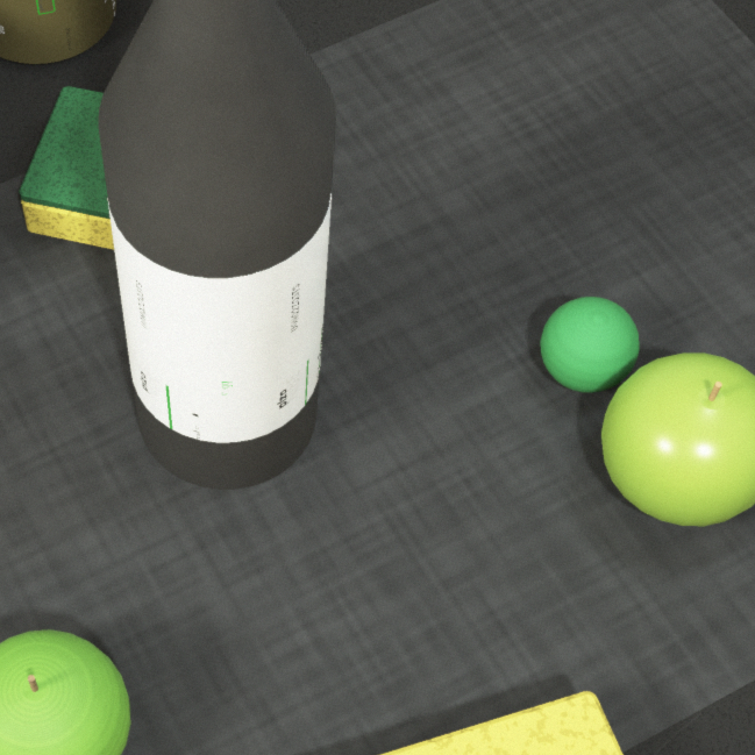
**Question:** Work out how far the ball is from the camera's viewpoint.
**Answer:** roughly 624 mm

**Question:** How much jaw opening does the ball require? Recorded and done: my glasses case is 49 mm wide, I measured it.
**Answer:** roughly 39 mm

